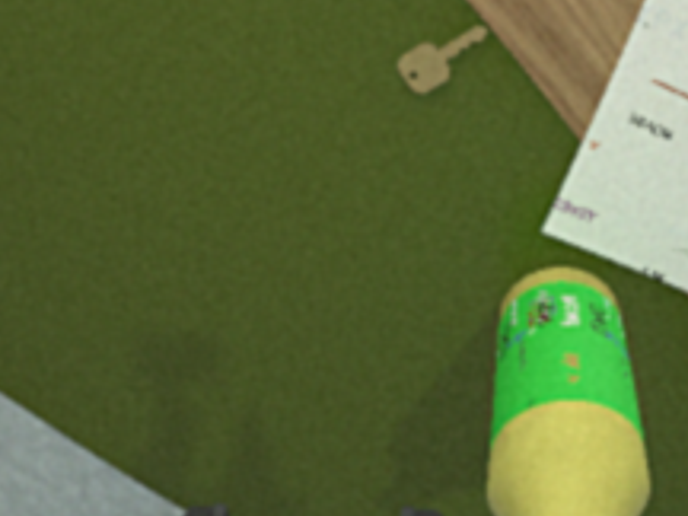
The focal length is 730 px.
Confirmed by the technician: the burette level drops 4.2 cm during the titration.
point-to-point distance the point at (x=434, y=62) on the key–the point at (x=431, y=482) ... 27.9 cm
